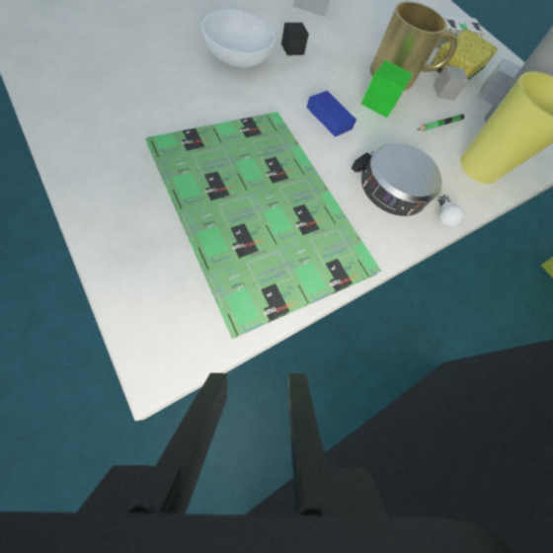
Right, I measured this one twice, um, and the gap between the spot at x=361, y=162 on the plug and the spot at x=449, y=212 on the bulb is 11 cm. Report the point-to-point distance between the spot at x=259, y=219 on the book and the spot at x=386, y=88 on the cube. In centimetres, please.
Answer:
25 cm.
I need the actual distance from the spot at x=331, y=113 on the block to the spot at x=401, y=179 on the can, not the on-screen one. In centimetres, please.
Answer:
12.6 cm.
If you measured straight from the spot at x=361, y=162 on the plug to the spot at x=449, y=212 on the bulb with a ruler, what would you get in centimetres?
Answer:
11 cm.
